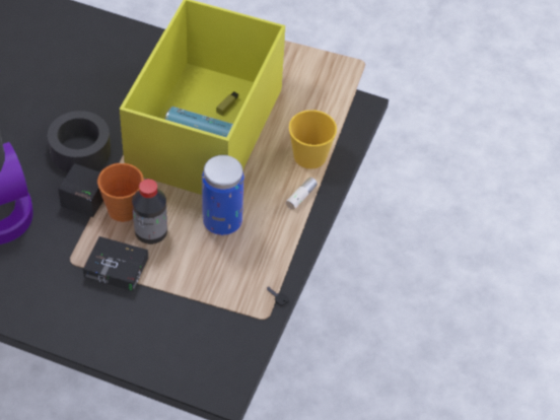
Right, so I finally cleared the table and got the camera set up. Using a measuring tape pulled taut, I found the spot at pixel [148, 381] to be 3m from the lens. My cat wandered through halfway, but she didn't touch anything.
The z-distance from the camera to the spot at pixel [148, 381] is 3m.
